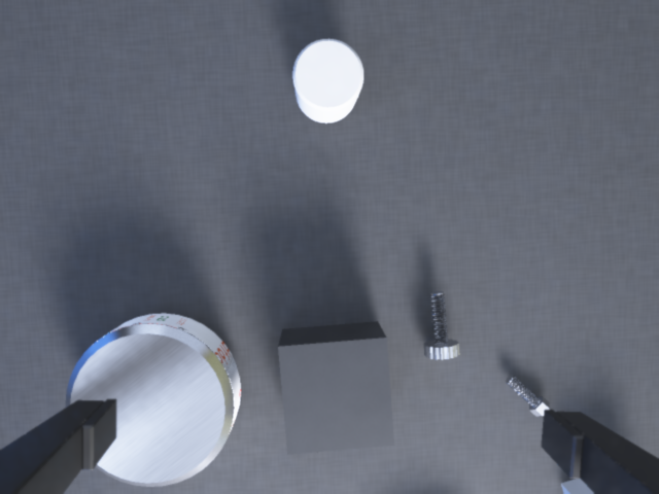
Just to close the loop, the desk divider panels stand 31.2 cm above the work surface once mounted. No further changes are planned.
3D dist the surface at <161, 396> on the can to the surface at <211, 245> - 8.4 cm
